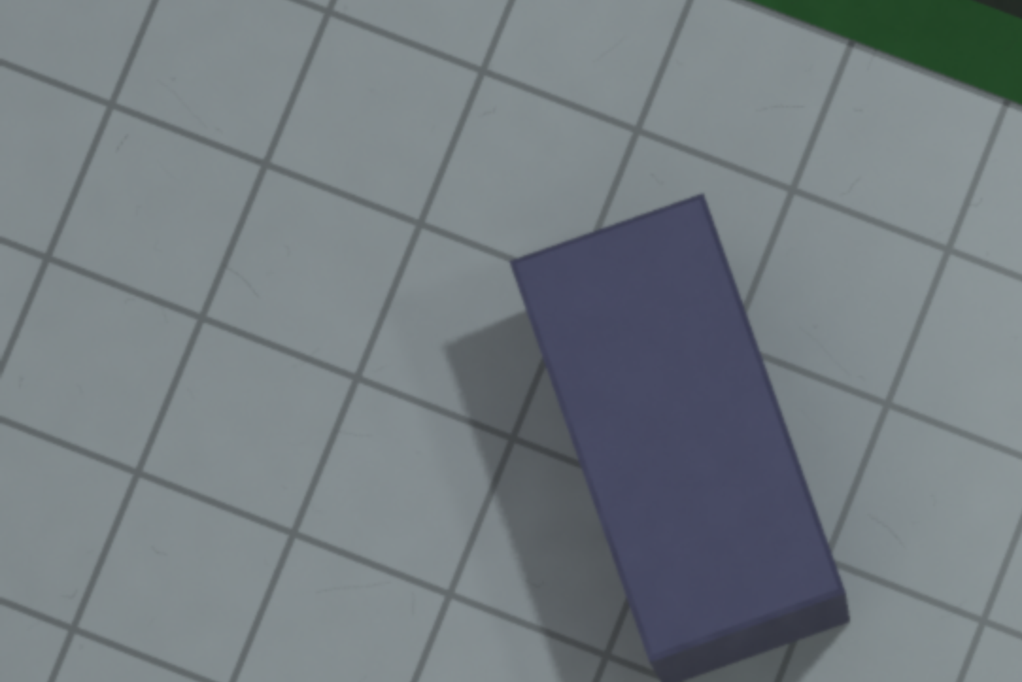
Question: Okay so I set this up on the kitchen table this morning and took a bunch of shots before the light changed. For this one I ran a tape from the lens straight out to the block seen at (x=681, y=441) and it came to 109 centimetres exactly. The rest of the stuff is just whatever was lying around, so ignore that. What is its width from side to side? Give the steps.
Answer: Depth = 109.0 cm, as given
Opposite edges: (585, 474), (779, 406)
Size in the image = sqrt((779 - 585)**2 + (474 - 406)**2) = 206 px
Focal length ~ 5210 px
Actual size = depth * size in the image / focal length = 109.0 * 206 / 5210 = 4.3 cm
